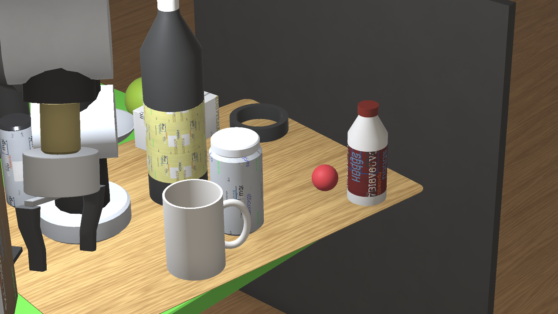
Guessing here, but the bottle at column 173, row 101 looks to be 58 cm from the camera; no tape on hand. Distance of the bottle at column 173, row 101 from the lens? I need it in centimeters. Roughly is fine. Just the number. 186
